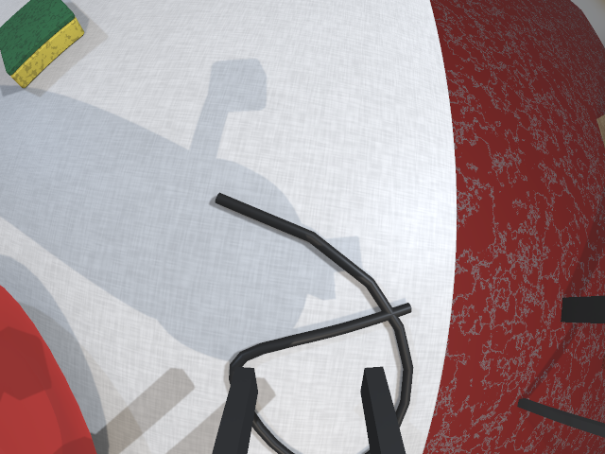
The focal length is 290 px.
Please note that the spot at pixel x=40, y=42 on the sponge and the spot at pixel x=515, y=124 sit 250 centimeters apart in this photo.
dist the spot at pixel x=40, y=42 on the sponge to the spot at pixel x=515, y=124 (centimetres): 250
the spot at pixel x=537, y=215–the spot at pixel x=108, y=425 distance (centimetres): 229.2
